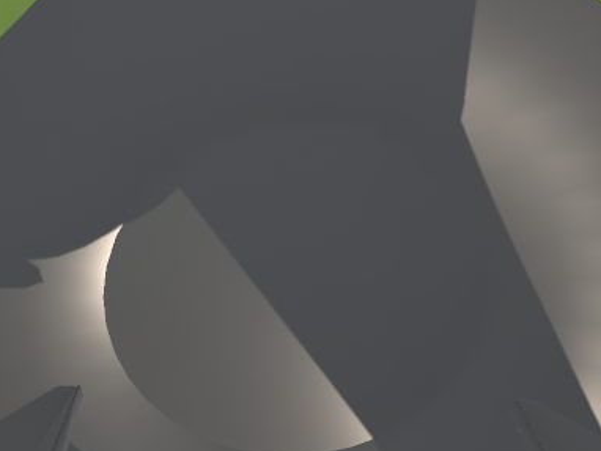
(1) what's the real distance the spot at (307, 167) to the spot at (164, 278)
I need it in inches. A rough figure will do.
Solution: 2 inches
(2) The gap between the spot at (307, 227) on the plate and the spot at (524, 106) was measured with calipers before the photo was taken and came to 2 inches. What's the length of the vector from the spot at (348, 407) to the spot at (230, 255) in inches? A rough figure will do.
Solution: 2 inches
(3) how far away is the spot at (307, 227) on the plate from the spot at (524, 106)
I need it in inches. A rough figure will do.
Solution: 2 inches
